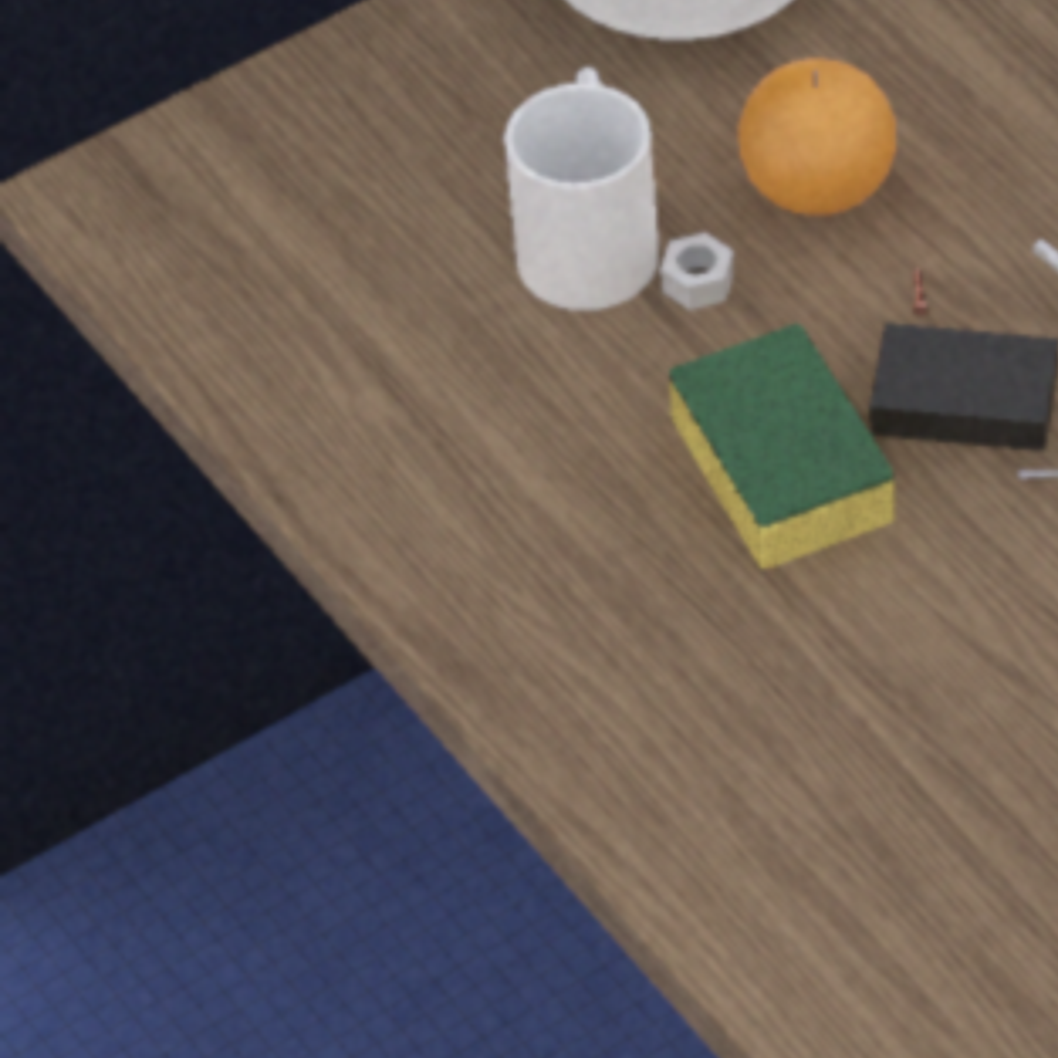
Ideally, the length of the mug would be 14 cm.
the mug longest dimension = 11 cm
